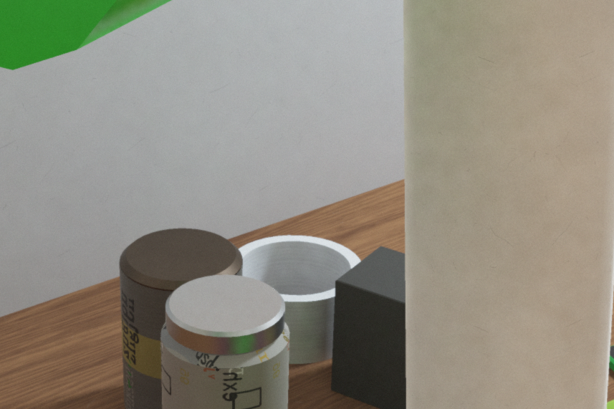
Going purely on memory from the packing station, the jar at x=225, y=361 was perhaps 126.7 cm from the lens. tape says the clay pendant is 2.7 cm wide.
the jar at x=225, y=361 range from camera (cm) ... 79.2
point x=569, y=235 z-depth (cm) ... 53.7
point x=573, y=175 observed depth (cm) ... 52.8
